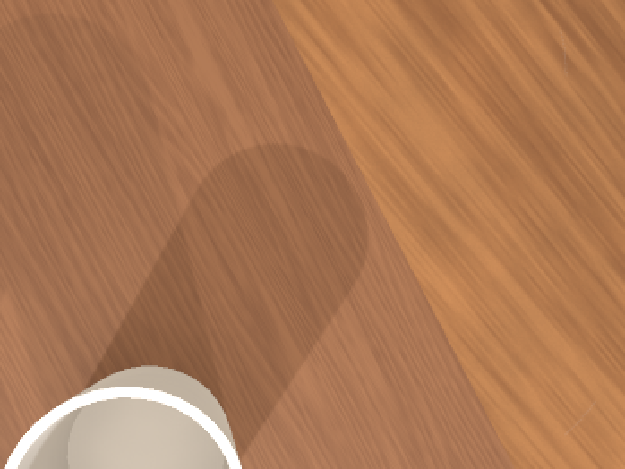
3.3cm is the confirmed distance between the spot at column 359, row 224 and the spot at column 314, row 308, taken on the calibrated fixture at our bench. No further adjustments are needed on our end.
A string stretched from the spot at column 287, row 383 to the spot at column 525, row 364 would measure 8.5cm.
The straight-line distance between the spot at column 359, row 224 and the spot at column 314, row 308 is 3.3cm.
